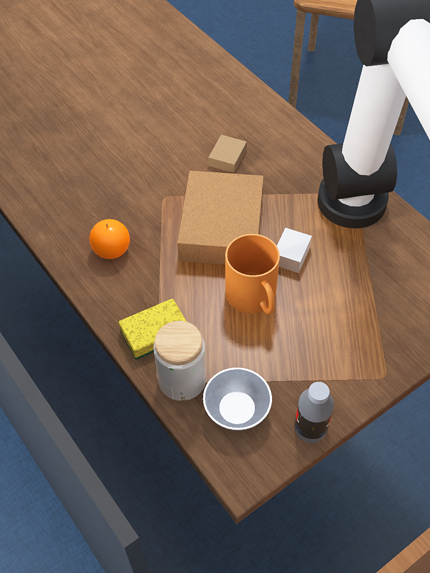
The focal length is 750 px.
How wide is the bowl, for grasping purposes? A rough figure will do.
0.11 metres
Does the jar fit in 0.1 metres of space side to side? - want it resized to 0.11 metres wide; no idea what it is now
Yep
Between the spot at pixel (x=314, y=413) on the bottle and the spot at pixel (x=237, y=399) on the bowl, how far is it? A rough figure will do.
0.16 metres
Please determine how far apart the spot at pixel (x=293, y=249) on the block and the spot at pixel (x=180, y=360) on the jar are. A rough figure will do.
0.36 metres
